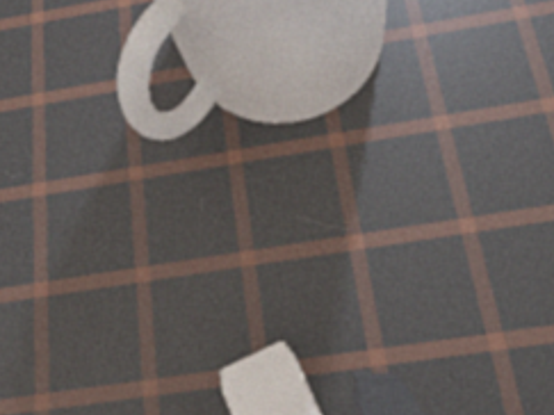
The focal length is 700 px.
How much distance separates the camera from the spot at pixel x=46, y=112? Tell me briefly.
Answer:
It's 310 mm away.
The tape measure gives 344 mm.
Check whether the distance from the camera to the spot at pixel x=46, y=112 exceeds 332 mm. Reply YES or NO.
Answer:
YES
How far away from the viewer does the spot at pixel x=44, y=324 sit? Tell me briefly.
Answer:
The depth is 318 mm.
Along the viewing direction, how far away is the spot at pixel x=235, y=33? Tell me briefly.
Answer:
246 mm.
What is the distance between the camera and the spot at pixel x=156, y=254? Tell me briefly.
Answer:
The camera is 320 mm from the spot at pixel x=156, y=254.
